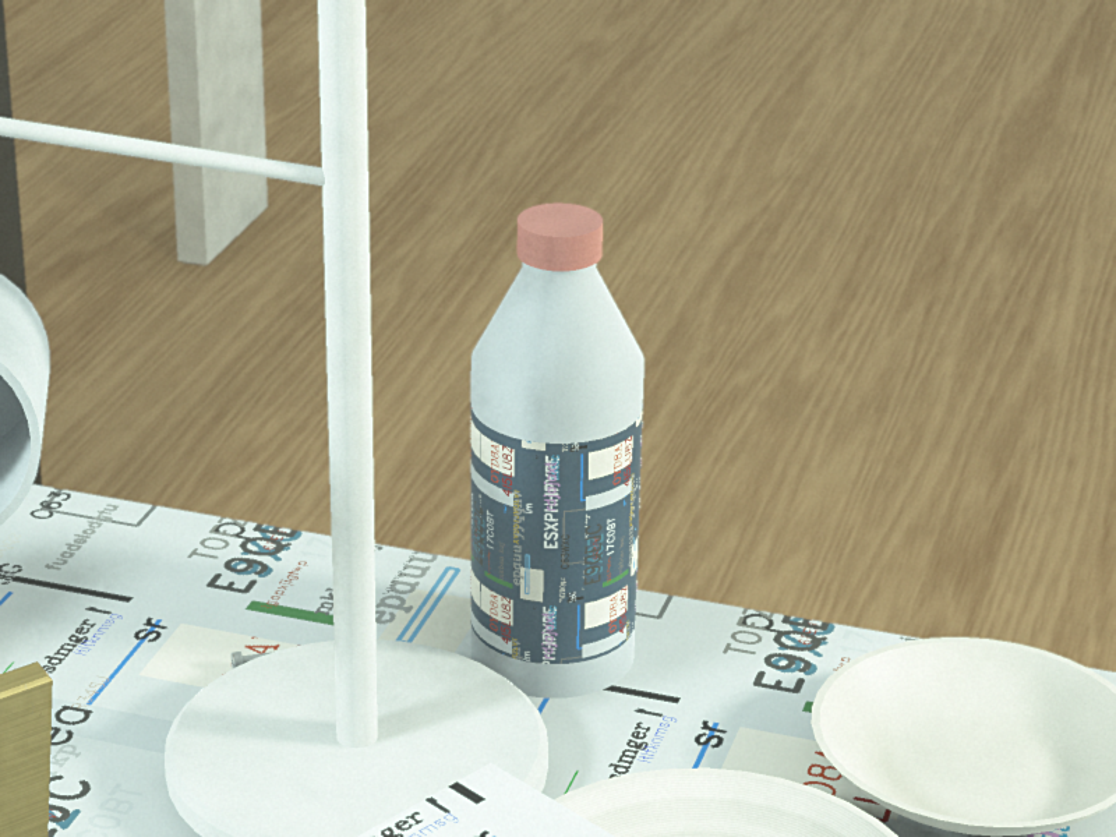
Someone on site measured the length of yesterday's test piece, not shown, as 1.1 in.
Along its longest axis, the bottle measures 7 in.
